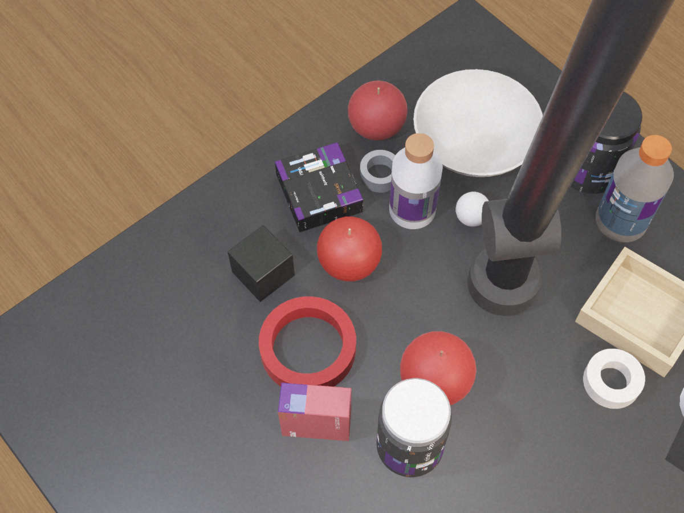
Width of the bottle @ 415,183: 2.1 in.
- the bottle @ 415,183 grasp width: 2.1 in.
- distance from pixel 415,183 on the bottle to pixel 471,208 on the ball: 3.5 in.
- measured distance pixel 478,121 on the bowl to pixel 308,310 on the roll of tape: 13.1 in.
